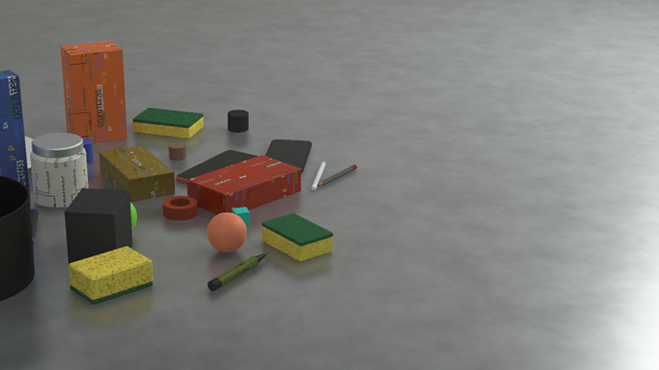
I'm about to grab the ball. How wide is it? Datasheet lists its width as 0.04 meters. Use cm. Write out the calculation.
Real span ≈ 4.0 cm (your figure)
No estimate is needed, so the answer is 4.0 cm.
